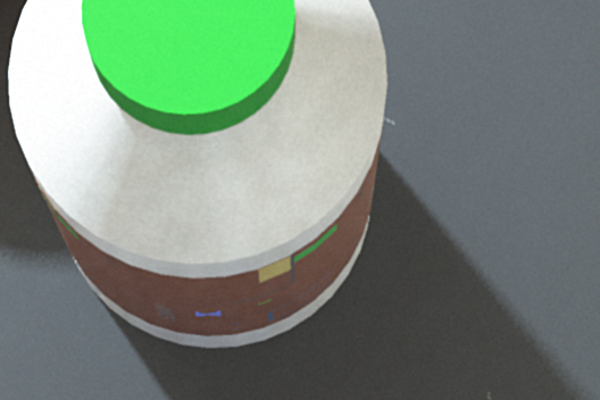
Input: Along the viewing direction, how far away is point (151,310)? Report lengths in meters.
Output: 0.449 m
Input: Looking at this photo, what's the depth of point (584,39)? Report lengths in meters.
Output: 0.493 m
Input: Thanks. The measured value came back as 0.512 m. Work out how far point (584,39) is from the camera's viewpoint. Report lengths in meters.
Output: 0.512 m
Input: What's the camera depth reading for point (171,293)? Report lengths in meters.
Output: 0.441 m
